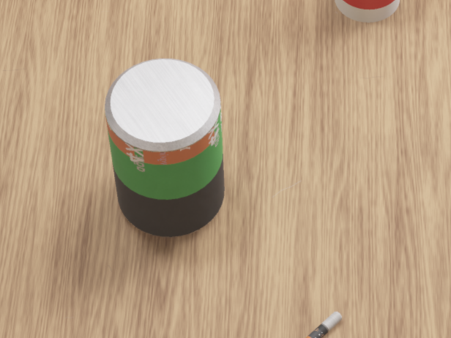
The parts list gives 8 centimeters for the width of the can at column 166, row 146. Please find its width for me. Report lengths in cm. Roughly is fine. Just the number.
8

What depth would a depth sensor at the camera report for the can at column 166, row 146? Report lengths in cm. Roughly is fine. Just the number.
107

